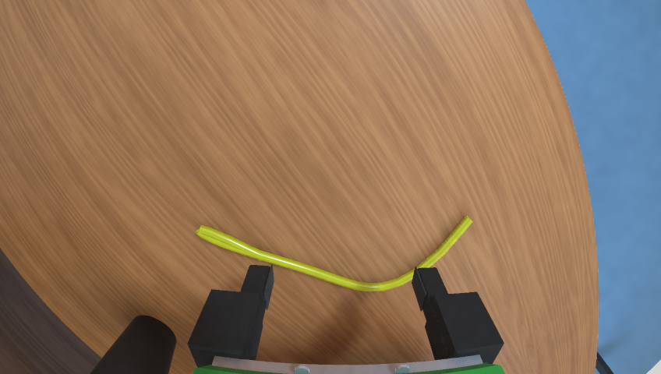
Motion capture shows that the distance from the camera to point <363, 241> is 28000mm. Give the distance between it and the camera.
About 214mm, going by the photo. Is 28000mm a typo?
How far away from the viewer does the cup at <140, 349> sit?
Its depth is about 198mm.
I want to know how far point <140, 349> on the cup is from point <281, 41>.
Roughly 250mm.
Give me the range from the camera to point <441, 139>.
Around 190mm.
